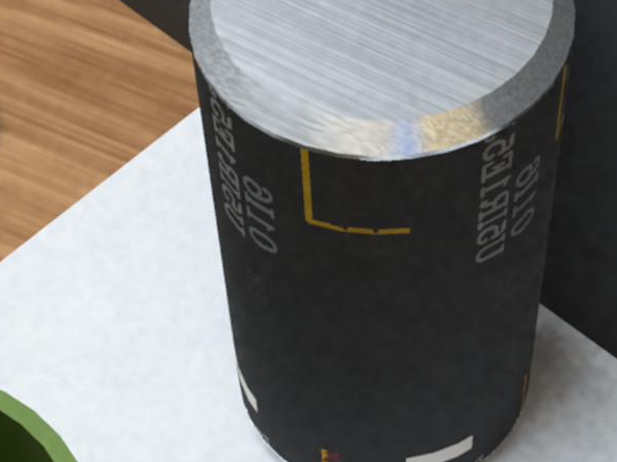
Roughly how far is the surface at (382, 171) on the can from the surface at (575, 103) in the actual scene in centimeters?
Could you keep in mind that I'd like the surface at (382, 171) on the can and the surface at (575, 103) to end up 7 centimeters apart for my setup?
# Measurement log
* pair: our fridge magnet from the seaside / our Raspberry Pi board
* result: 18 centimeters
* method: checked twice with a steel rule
7.6 centimetres
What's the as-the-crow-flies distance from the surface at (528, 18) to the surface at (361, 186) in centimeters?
4 centimetres
